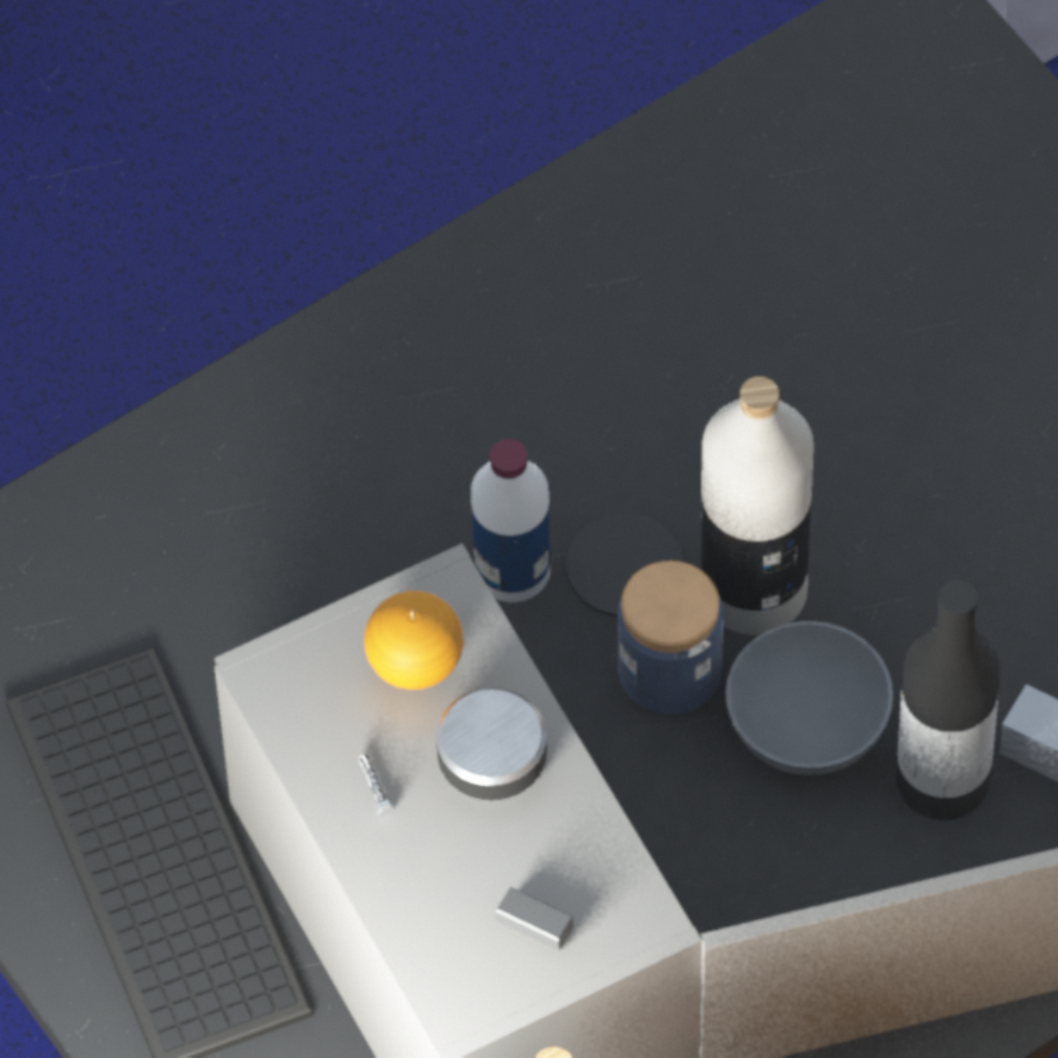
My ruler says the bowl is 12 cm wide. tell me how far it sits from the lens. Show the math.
Real size = 12.0 cm (given)
Opposite edges: (753, 641), (865, 753)
Size in pixels = sqrt((865 - 753)^2 + (753 - 641)^2) = 158 px
Focal length ≈ 6610 px
Depth = focal length * real size / size in pixels = 6610 * 12.0 / 158 = 502.0 cm
